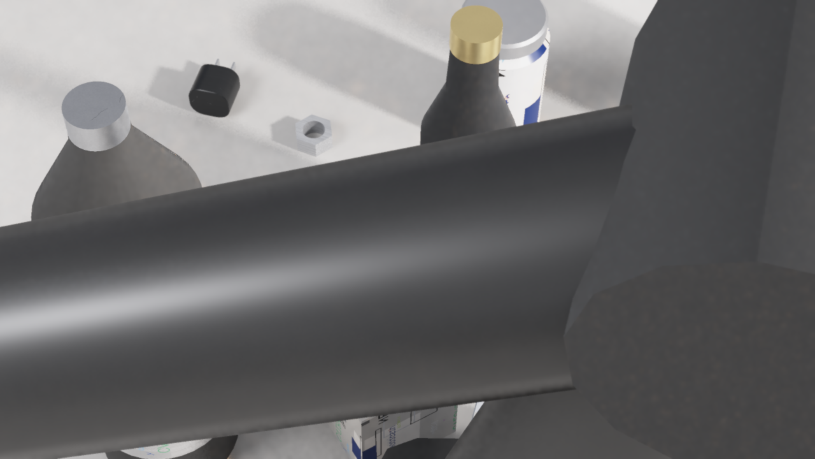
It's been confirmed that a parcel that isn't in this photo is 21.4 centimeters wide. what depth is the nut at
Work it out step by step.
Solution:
True size ≈ 2.5 cm
Edge pixels: (296, 137), (331, 133)
Size in the image = sqrt((331 - 296)^2 + (137 - 133)^2) = 35 px
Focal length ≈ 1470 px
Depth = focal length * true size / size in the image = 1470 * 2.5 / 35 = 105.0 cm
